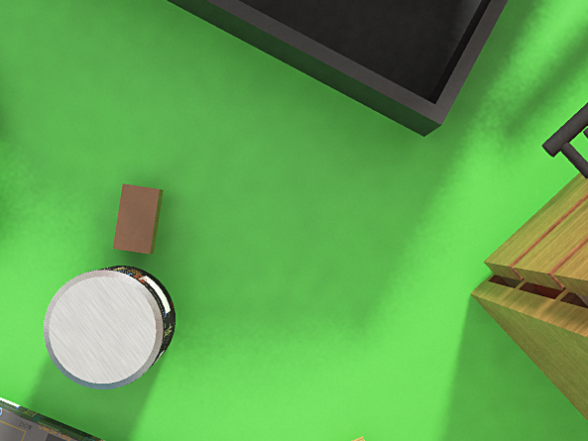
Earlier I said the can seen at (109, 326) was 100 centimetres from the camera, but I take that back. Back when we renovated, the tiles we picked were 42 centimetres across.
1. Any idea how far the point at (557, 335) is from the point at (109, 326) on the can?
31 centimetres.
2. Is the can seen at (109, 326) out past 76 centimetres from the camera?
Yes.
